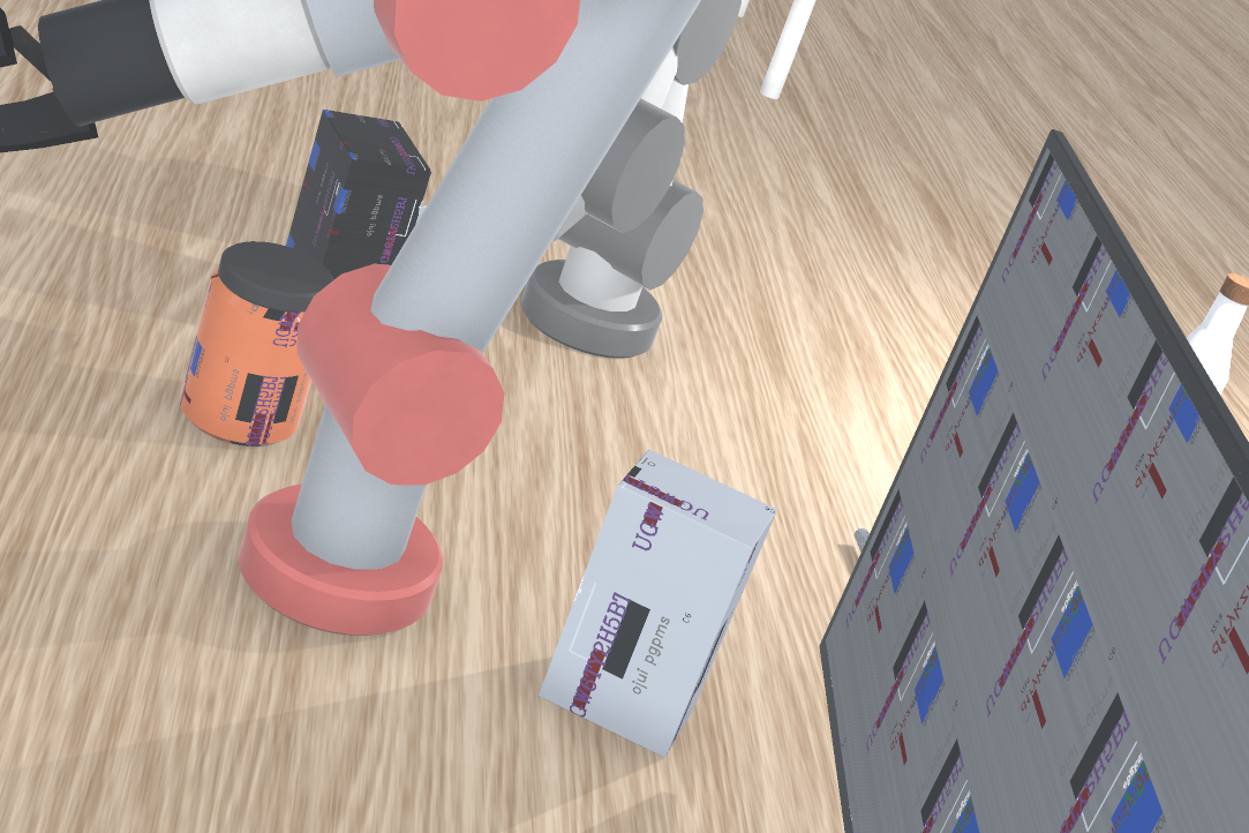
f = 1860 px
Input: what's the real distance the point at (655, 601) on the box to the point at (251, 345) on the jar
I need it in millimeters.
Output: 357 mm
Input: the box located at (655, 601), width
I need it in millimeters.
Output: 94 mm
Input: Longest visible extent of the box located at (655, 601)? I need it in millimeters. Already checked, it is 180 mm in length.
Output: 180 mm
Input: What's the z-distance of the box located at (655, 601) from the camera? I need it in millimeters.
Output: 1176 mm
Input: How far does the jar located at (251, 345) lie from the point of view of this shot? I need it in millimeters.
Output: 1322 mm
